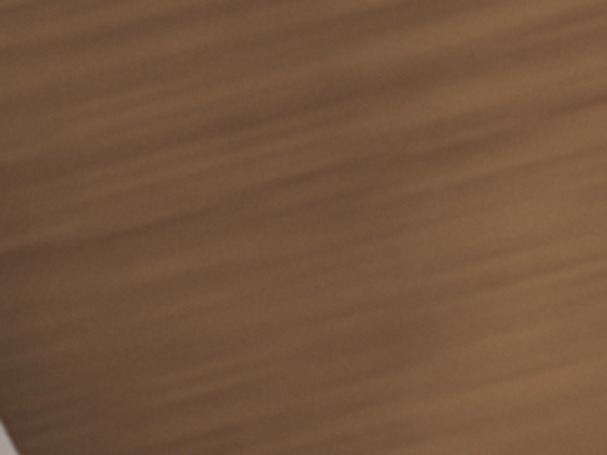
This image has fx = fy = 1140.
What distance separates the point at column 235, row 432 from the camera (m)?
0.14 m

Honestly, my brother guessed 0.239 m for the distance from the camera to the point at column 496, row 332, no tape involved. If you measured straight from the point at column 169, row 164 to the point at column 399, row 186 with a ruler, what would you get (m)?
0.029 m

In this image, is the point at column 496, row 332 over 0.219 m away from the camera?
no

